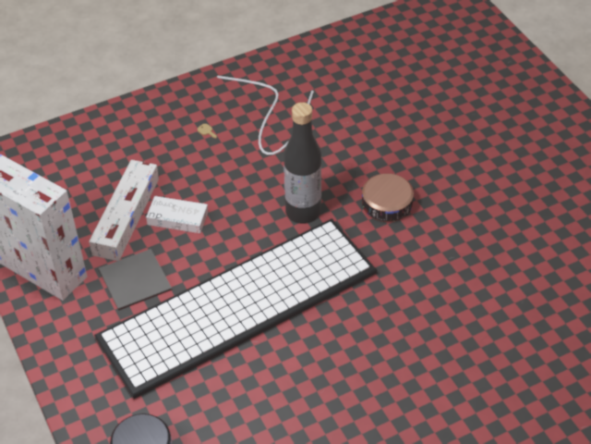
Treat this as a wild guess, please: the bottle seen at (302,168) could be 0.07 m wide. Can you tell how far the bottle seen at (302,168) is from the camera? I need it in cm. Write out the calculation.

Real span: about 5.8 cm
Edge pixels: (283, 163), (320, 163)
Span in the image = 320 - 283 = 37 px
Focal length: about 1150 px
Depth = focal length * real span / span in the image = 1150 * 5.8 / 37 = 180.3 cm
